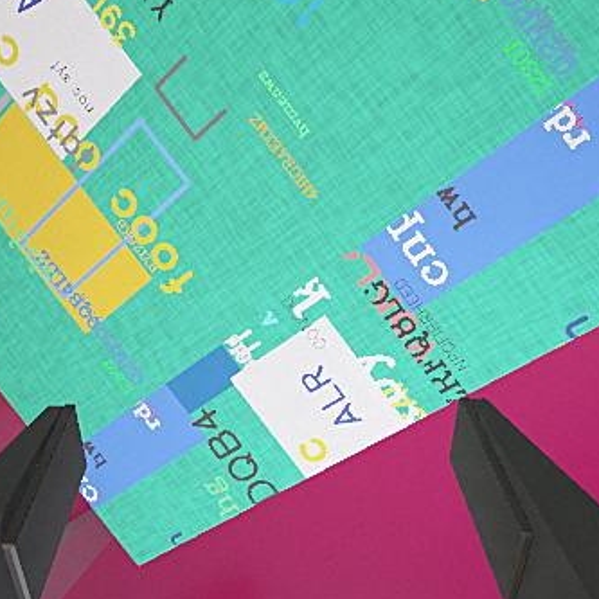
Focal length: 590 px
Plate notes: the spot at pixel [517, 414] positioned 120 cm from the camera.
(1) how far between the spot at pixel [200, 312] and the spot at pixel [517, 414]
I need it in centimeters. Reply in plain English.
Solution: Straight line: 99 cm.
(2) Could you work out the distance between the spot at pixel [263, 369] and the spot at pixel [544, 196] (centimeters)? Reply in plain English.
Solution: I get 19 cm.
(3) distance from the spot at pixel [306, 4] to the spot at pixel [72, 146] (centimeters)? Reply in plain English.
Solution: 17 cm
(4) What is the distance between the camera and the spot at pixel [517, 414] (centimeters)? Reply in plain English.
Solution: No need to estimate: it's 120 cm.
